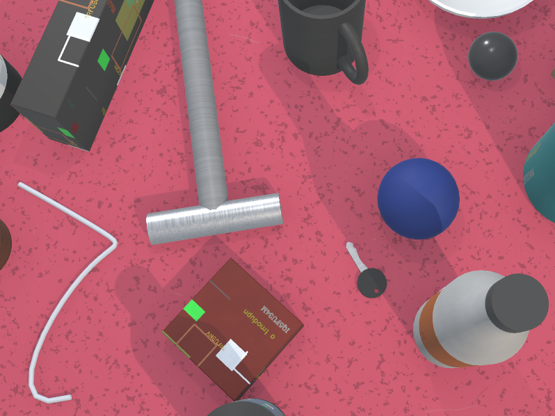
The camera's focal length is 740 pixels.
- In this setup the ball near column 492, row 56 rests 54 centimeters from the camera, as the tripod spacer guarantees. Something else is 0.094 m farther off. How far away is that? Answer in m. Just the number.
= 0.634
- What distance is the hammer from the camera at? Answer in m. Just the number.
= 0.542
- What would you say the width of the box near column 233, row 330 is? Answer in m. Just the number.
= 0.068
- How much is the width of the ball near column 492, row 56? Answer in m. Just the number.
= 0.035
